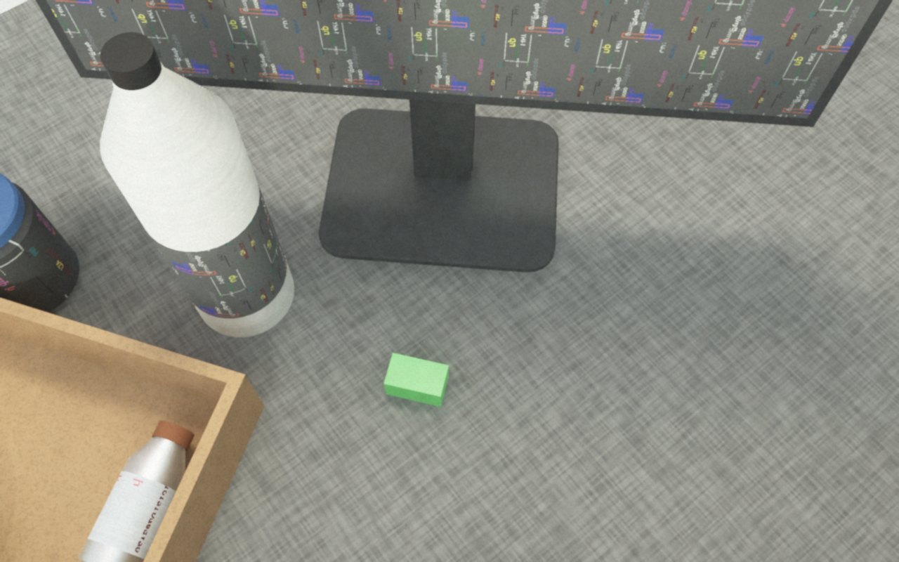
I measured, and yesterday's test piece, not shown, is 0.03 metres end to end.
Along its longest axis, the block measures 0.05 metres.
